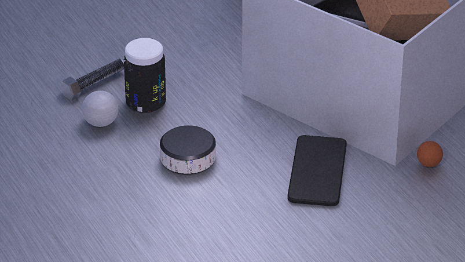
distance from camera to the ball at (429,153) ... 2.4 m.
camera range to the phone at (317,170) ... 2.4 m.
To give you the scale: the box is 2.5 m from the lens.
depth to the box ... 2.5 m.
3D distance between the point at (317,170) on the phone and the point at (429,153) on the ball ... 0.2 m.
